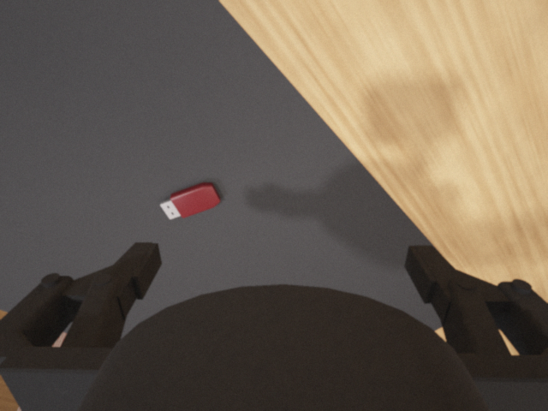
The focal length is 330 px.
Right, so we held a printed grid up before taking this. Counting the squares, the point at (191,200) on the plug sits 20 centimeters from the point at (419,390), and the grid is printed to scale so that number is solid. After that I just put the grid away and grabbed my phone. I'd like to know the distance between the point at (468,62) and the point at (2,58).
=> 26 centimeters
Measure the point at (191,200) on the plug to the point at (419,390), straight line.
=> 20 centimeters
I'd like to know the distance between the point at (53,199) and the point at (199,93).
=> 12.2 centimeters
